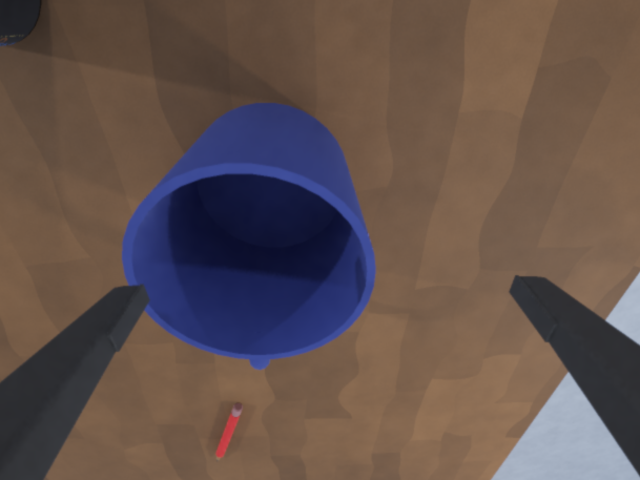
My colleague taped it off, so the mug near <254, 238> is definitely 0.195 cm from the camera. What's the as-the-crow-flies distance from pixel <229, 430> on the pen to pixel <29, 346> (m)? around 0.173 metres
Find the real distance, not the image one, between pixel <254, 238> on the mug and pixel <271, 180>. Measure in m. around 0.039 metres
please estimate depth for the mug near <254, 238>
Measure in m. That 0.195 cm doesn't fit this picture. I'd estimate 0.195 metres.
